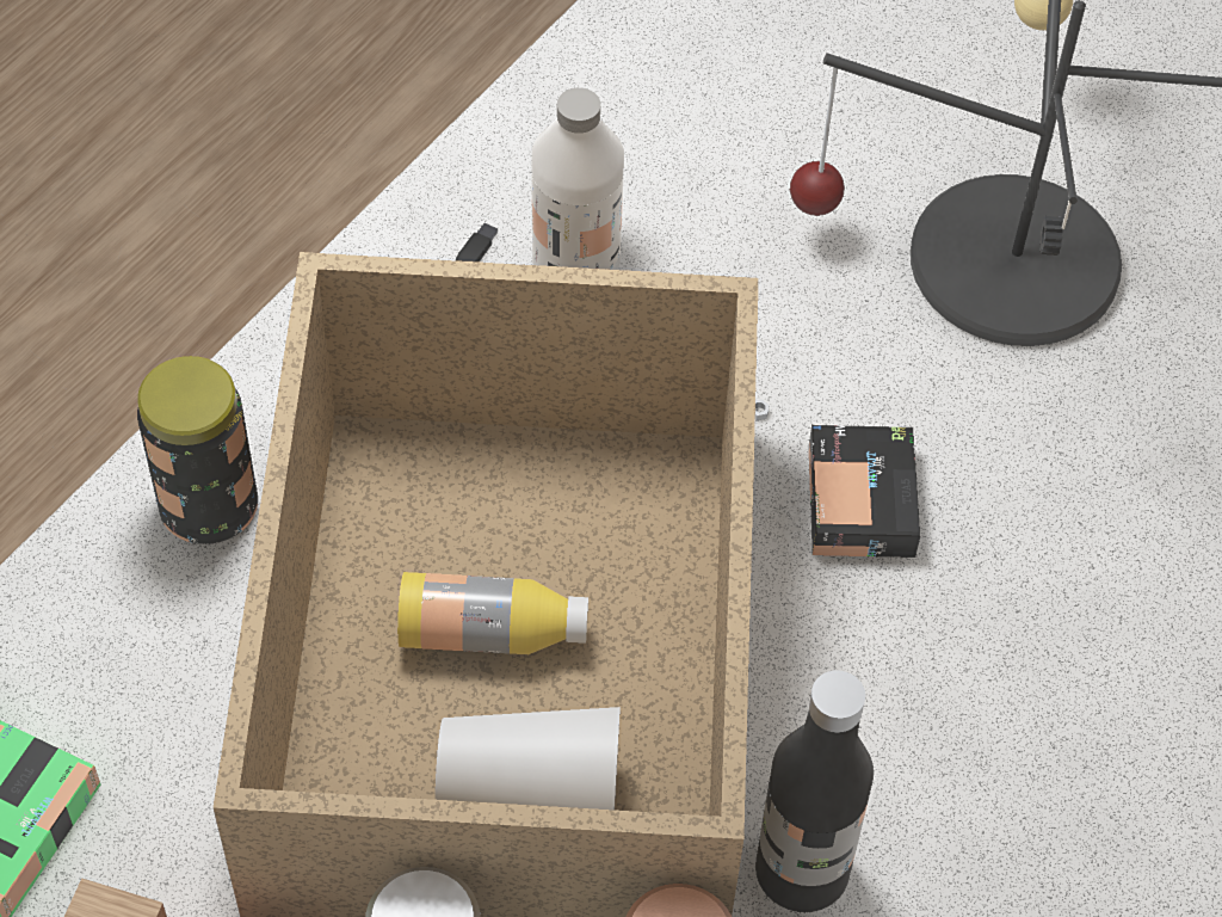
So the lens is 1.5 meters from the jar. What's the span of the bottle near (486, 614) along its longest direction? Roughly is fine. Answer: 0.1 meters.
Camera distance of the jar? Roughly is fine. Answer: 1.5 meters.
